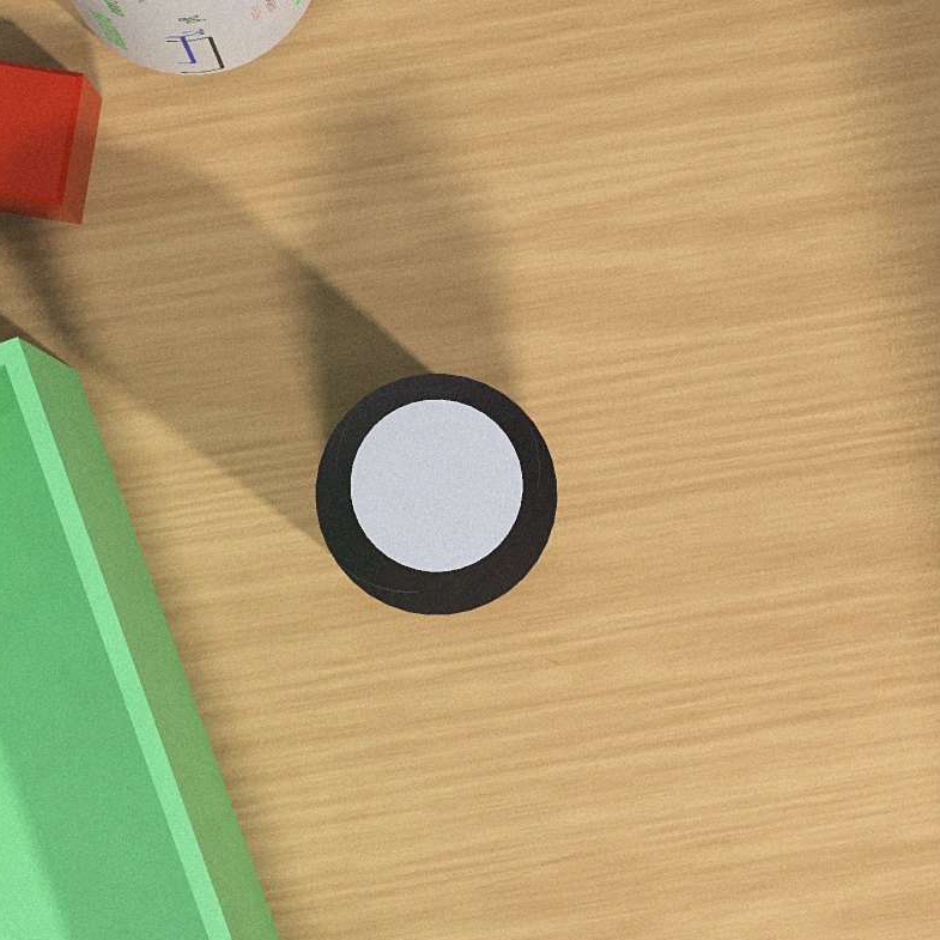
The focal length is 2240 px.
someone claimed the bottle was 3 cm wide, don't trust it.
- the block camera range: 50 cm
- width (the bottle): 5 cm
